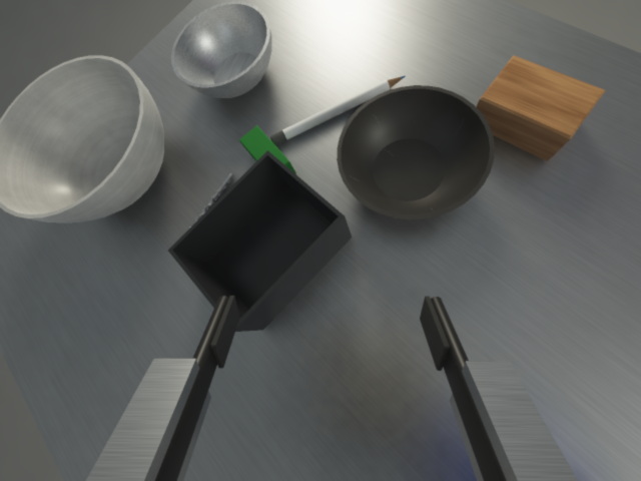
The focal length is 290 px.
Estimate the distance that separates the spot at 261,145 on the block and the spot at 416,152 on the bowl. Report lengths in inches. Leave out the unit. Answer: 5
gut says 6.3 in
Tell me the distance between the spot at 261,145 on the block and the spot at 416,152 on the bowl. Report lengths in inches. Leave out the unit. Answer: 5
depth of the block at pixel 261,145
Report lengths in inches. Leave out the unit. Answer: 9.6
